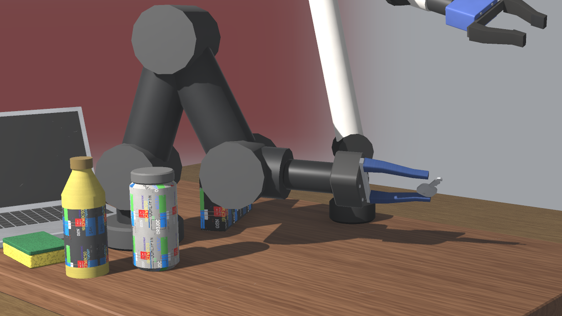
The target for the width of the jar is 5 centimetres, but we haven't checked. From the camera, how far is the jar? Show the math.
Actual span ≈ 6.3 cm
Endpoints: (131, 220), (177, 217)
Span in pixels = √((177 − 131)² + (220 − 217)²) = 46 px
Focal length ≈ 850 px
Depth = focal length × actual span ÷ span in pixels = 850 × 6.3 ÷ 46 = 116.4 cm
